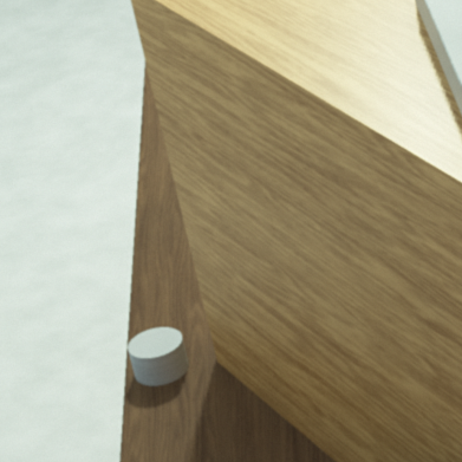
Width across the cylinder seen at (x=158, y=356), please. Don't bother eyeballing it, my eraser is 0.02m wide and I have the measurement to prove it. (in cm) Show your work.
Distance ≈ 171.9 cm
Opposite edges: (131, 363), (185, 349)
Span in the image = √((185 - 131)² + (363 - 349)²) = 56 px
Focal length ≈ 2180 px
Real span = distance × span in the image / focal length = 171.9 × 56 / 2180 = 4.4 cm
